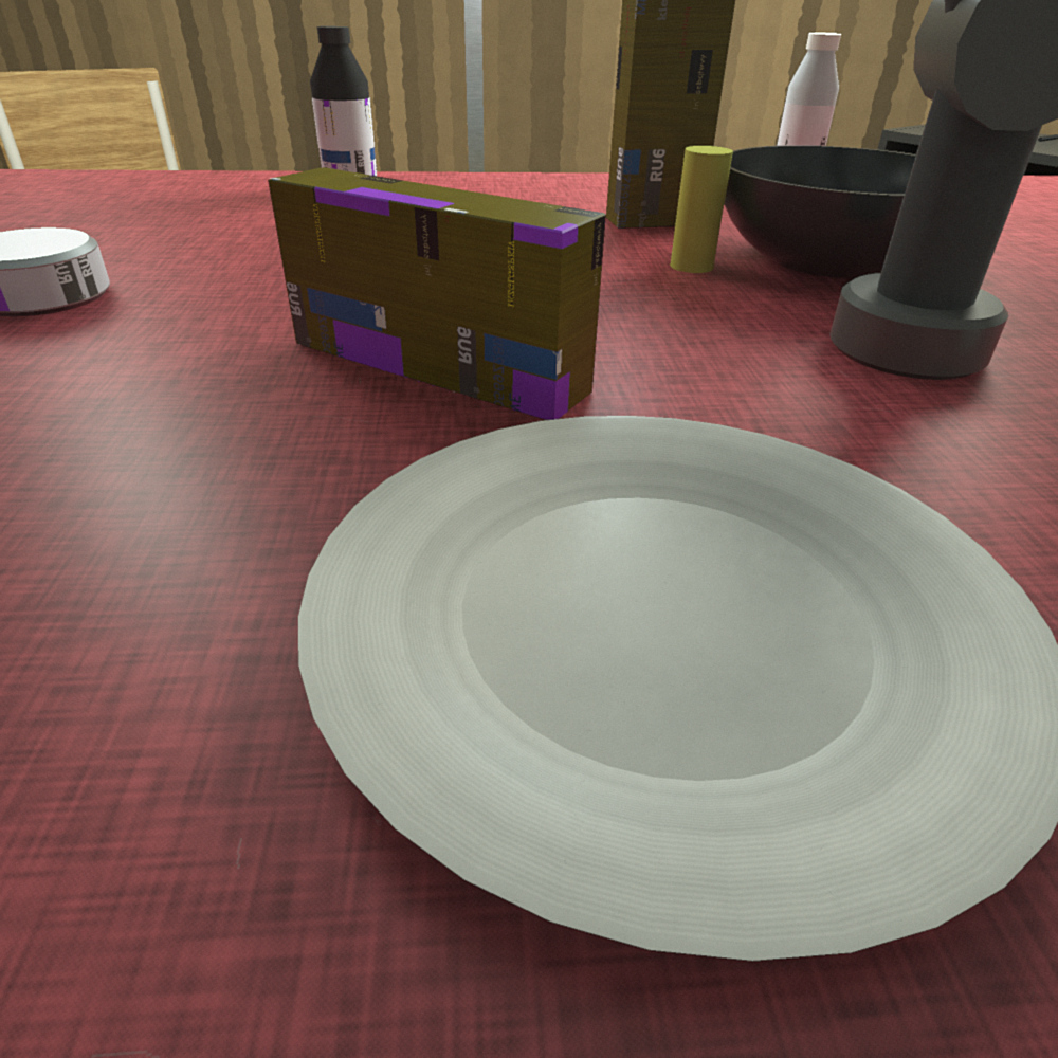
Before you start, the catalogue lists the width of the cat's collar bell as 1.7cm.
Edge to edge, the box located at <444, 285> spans 10cm.
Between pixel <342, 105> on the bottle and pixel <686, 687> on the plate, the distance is 71cm.
